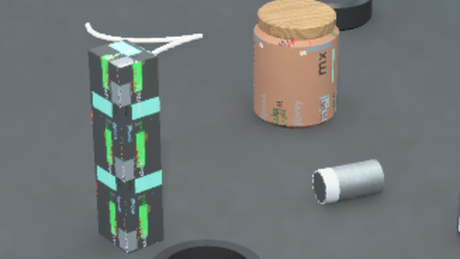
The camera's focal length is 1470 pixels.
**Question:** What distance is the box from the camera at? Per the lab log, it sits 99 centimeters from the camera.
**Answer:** 99 centimeters

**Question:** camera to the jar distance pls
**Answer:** 118 centimeters

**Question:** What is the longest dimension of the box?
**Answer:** 15 centimeters

